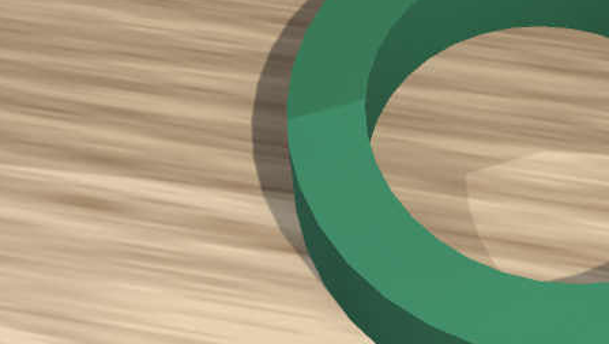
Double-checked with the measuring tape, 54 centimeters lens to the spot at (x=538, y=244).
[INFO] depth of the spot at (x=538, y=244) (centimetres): 54
